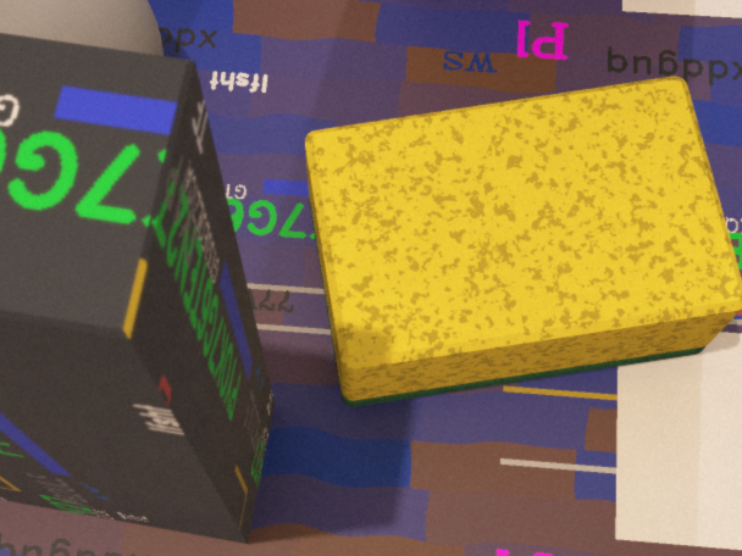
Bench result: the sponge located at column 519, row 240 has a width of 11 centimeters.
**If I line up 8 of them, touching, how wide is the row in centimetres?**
88 centimeters

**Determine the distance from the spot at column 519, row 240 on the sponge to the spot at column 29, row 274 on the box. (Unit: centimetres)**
19.2 centimeters

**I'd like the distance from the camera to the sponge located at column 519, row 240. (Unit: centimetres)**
33 centimeters

